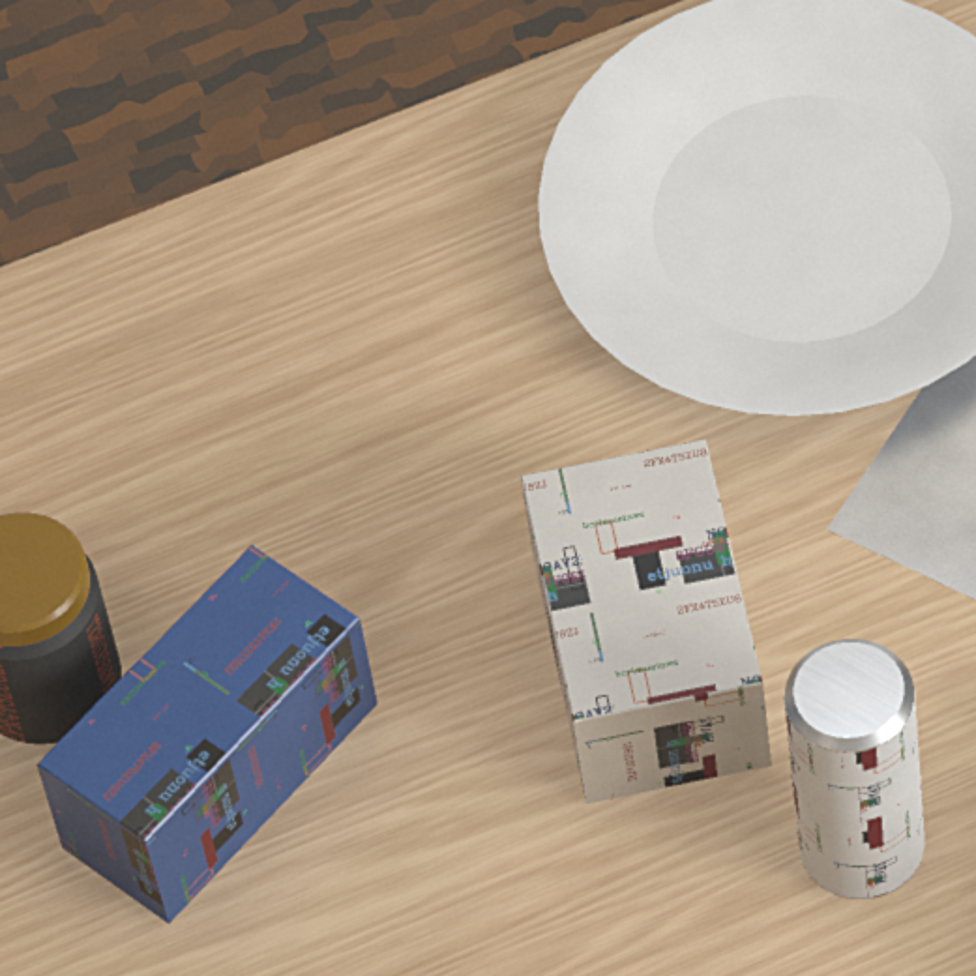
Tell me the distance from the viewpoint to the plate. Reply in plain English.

The plate has a depth from the camera of 2.84 metres.

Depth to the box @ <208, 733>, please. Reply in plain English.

In camera coordinates, the box @ <208, 733> has a depth of 2.6 metres.

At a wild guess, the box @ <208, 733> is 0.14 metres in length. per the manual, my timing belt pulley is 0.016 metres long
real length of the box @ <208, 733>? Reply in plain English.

The longest visible dimension of the box @ <208, 733> is 0.15 metres.

